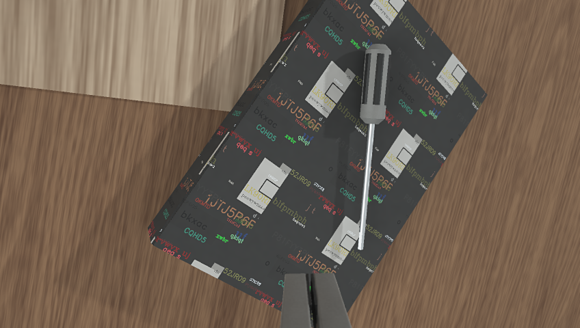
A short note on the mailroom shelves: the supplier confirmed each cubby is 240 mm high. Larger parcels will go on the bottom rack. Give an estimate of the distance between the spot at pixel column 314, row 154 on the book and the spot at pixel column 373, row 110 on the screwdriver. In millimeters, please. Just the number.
37
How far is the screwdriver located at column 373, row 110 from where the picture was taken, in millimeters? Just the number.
202
